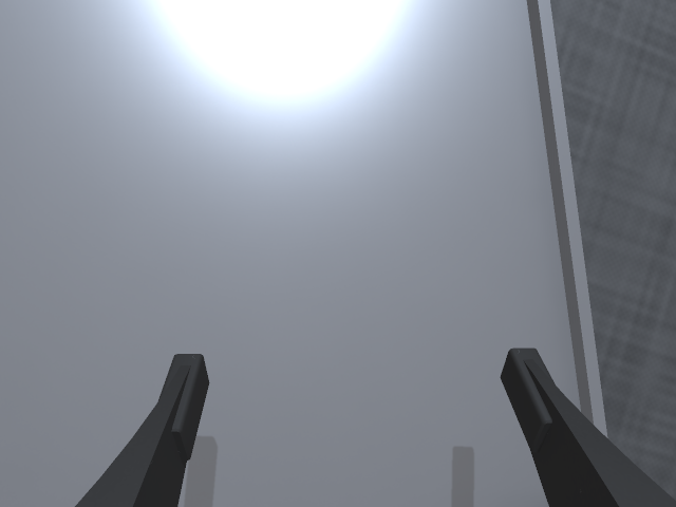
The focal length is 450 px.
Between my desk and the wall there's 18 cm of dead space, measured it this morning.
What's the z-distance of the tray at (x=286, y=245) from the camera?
~17.3 cm
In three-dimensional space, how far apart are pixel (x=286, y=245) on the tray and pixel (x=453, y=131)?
~8.2 cm
